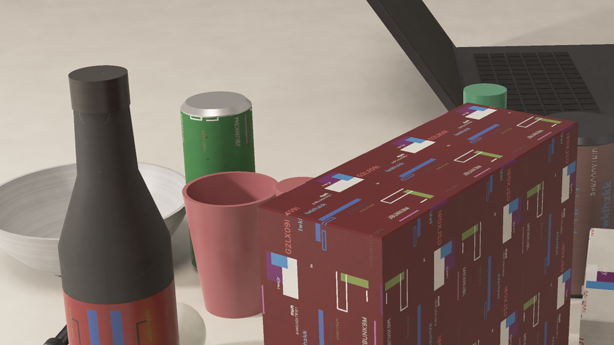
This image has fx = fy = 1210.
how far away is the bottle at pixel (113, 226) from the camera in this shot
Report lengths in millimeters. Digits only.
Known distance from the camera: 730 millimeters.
730

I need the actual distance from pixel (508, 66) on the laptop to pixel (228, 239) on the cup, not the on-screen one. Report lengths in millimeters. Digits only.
772

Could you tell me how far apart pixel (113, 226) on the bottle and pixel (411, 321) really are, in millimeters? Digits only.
232

